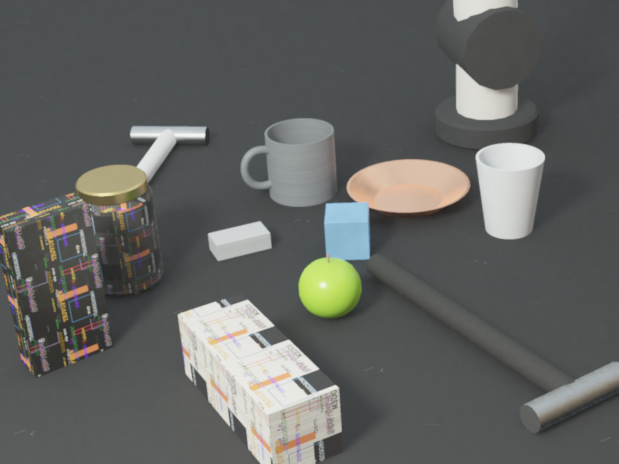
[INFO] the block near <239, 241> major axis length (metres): 0.07
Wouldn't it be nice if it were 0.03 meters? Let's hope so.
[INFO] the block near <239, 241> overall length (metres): 0.07
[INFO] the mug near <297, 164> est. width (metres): 0.12
